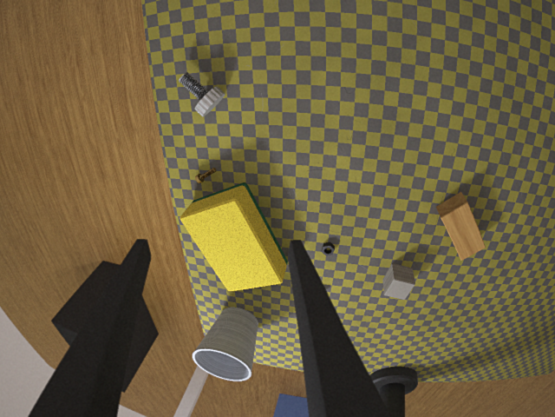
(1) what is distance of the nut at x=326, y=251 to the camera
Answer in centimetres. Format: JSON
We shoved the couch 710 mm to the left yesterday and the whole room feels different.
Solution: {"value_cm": 32.4}
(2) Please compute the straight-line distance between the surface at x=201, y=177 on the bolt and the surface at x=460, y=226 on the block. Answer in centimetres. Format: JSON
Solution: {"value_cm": 26.4}
